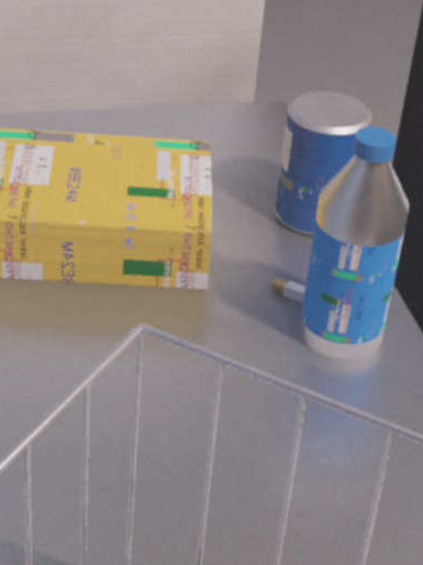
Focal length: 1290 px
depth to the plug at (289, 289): 1.086 m
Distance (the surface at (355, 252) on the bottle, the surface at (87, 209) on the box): 0.236 m
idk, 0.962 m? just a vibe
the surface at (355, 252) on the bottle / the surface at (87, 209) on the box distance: 0.236 m
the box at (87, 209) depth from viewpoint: 1.071 m
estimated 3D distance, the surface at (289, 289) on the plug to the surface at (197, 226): 0.096 m
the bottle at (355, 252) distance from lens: 0.97 m
